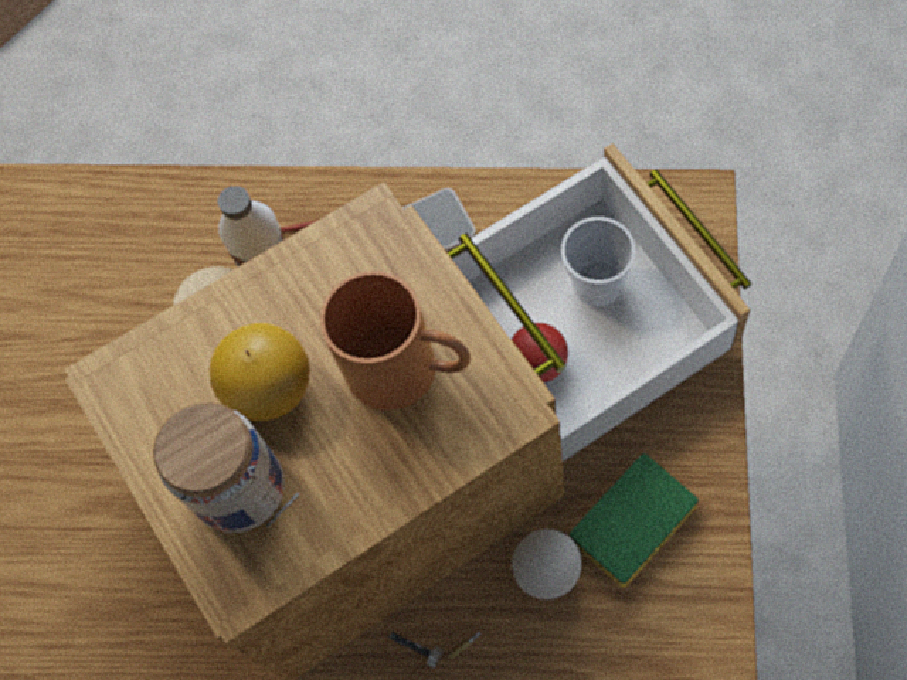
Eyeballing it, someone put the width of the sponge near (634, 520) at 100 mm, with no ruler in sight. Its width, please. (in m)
0.076 m
